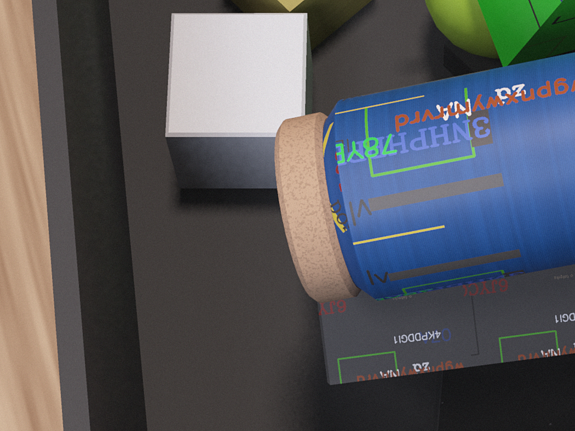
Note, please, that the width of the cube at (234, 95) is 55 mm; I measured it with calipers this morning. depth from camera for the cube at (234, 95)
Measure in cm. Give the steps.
Real size ≈ 5.5 cm (as stated)
Opposite edges: (167, 100), (312, 100)
Size in the image = 312 - 167 = 145 px
Focal length ≈ 1990 px
Depth = focal length · real size / size in the image = 1990 · 5.5 / 145 = 75.5 cm
